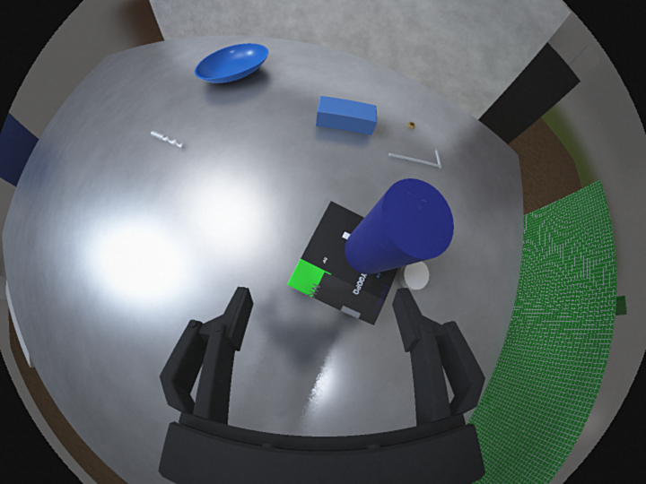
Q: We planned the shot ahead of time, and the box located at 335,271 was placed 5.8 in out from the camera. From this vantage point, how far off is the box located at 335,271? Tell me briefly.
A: 5.8 in.
